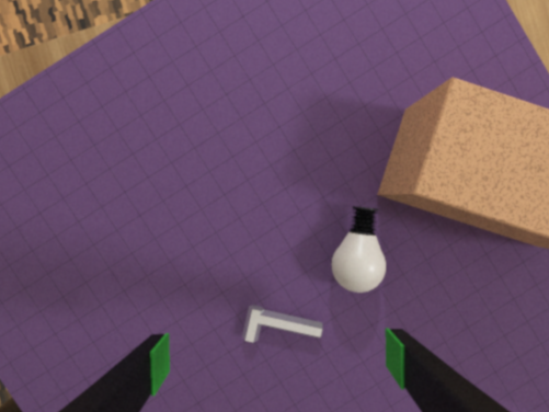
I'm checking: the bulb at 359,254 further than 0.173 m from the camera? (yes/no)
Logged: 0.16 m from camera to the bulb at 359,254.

no

